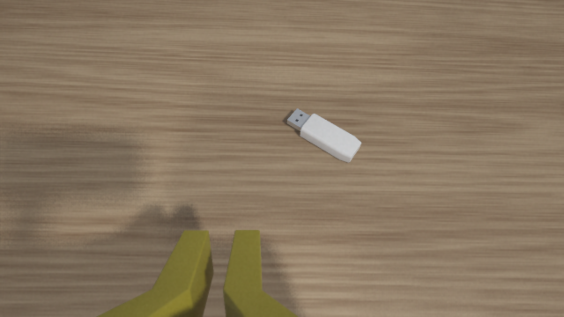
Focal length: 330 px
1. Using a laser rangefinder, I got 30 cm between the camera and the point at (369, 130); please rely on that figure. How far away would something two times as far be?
That comes to 60 cm.
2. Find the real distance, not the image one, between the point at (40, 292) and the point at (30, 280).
1.2 cm
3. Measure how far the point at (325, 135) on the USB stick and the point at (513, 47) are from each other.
25.1 cm
